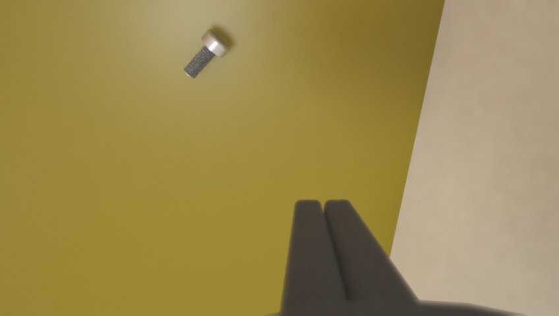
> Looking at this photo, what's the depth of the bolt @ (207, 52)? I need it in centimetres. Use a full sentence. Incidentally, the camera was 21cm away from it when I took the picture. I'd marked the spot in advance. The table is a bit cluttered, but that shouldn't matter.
In camera coordinates, the bolt @ (207, 52) has a depth of 21cm.
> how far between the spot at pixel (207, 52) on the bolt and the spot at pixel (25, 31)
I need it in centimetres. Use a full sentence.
Measured in 3D, the distance from the spot at pixel (207, 52) on the bolt to the spot at pixel (25, 31) is 10cm.
